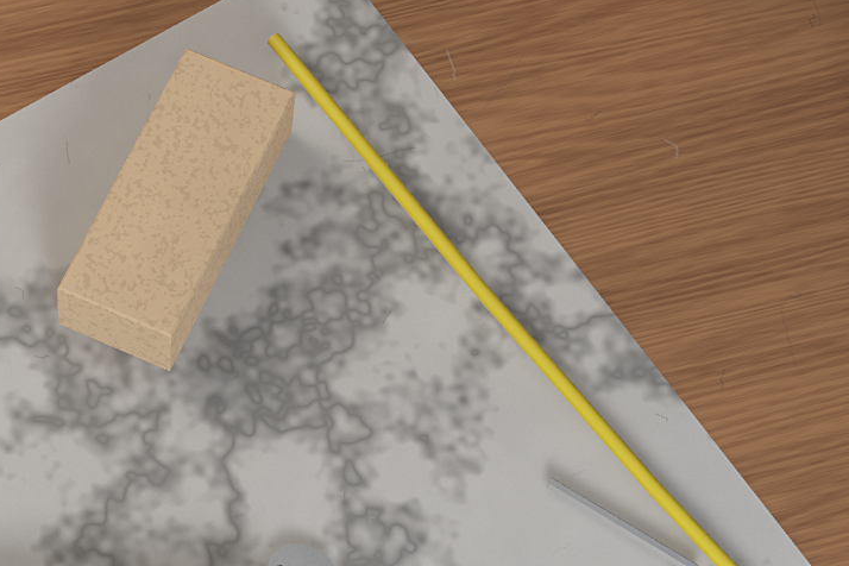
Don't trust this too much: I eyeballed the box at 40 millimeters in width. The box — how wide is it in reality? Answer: 47 millimeters.
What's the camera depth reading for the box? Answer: 1044 millimeters.
